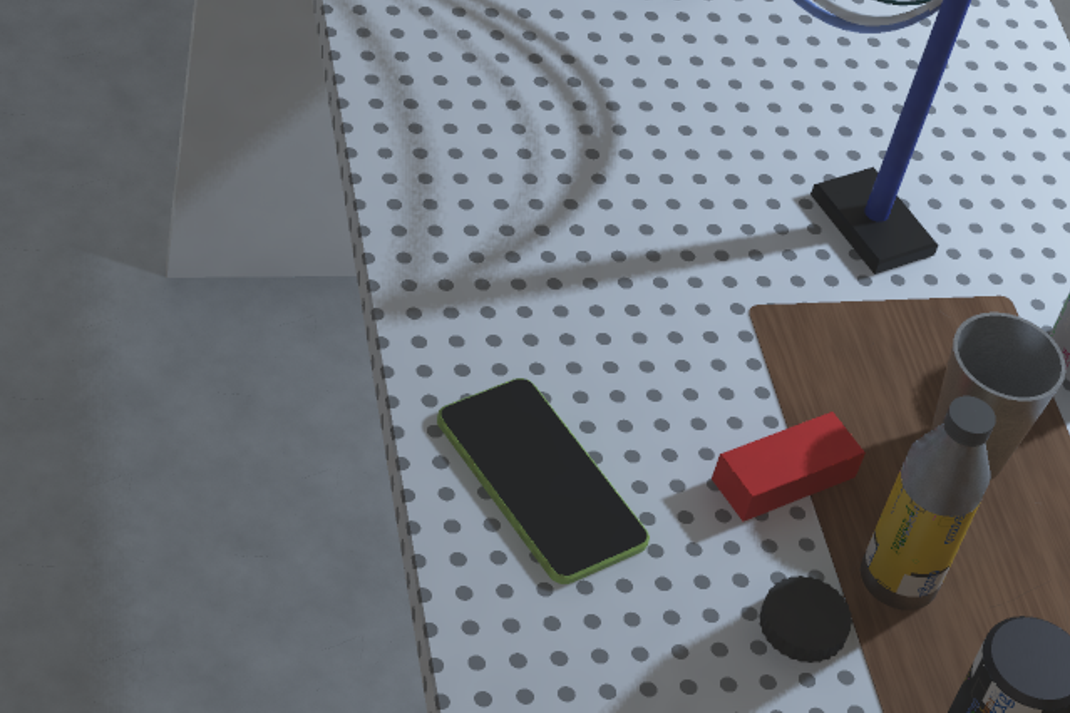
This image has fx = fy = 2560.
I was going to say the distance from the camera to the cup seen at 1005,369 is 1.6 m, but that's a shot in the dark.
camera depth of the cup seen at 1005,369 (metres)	1.8
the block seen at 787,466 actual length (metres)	0.1
